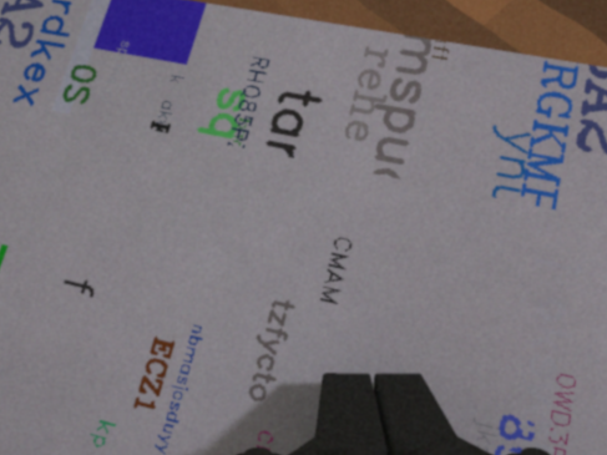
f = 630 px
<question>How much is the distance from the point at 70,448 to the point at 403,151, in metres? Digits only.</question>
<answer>0.1</answer>
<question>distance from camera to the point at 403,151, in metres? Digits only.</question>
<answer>0.146</answer>
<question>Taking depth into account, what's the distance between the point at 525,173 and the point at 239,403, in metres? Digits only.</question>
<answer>0.082</answer>
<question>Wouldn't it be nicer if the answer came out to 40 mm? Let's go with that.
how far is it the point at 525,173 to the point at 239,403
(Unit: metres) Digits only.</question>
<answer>0.082</answer>
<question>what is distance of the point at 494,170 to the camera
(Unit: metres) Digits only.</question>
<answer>0.143</answer>
